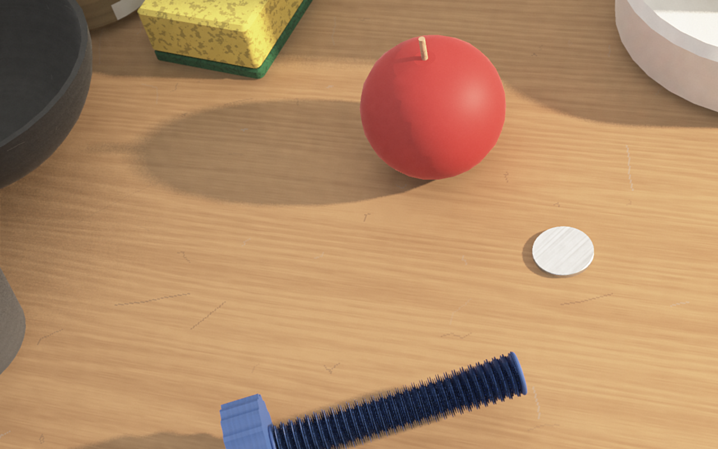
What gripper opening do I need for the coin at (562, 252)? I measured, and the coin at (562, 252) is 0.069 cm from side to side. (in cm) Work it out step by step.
0.069 cm can't be right, so I'll go by the picture.
Distance ≈ 40.9 cm
Edge pixels: (532, 252), (593, 252)
Span in the image = 593 − 532 = 61 px
Focal length ≈ 1050 px
Real span = distance × span in the image ÷ focal length = 40.9 × 61 ÷ 1050 = 2.4 cm
